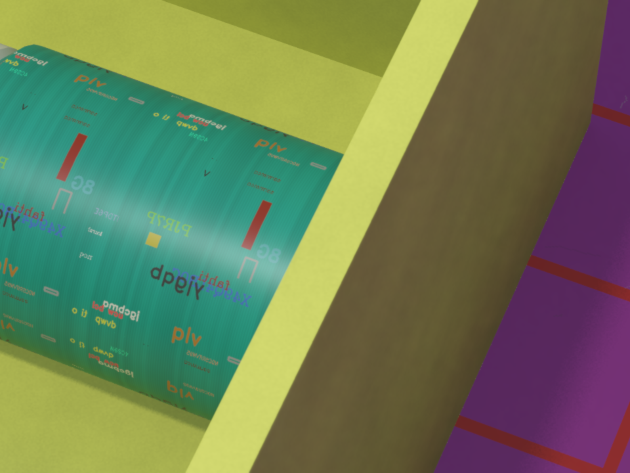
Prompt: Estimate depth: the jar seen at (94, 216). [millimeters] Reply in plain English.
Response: Measured from the camera, the jar seen at (94, 216) is 711 mm away.

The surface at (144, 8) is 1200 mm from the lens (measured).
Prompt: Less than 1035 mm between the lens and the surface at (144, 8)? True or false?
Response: False.

